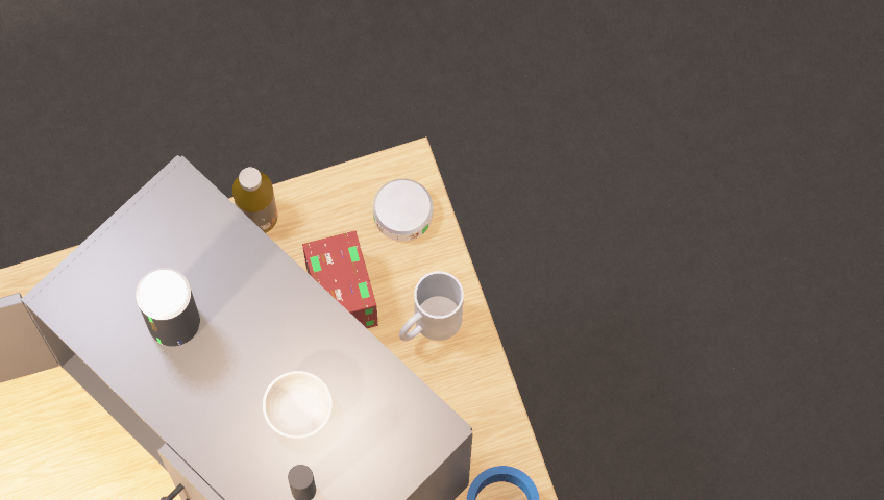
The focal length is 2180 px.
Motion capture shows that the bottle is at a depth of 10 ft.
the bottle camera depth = 10 ft
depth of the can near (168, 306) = 9 ft
